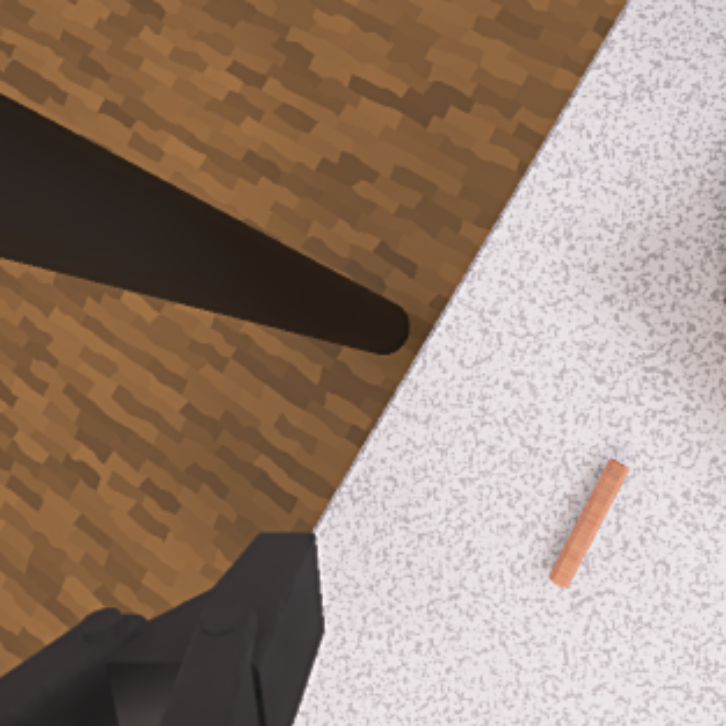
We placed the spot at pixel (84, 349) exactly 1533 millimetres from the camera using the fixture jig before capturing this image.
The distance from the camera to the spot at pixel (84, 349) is 1533 millimetres.
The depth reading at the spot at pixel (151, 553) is 1427 millimetres.
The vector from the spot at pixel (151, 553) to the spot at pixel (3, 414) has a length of 507 millimetres.
